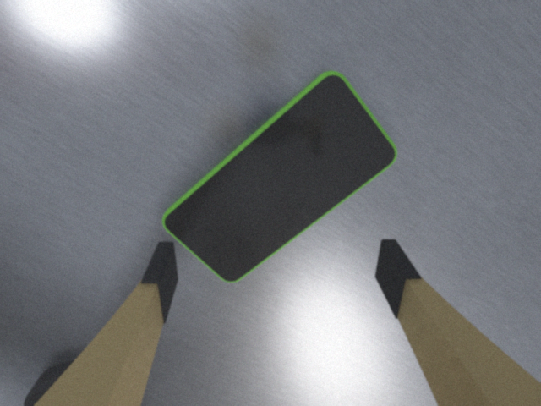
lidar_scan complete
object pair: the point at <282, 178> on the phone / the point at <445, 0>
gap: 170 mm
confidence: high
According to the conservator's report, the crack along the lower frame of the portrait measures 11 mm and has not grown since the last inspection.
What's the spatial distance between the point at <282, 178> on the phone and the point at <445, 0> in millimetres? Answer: 170 mm, going by the figure you gave.
